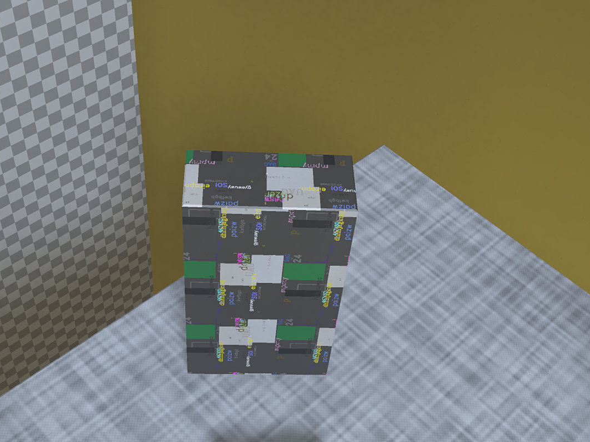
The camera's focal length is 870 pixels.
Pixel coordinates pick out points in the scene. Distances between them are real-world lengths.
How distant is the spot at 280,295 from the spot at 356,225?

6.6 inches

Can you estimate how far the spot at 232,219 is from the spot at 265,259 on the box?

1.4 inches

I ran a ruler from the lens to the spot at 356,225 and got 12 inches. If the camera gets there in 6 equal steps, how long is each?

2 inches

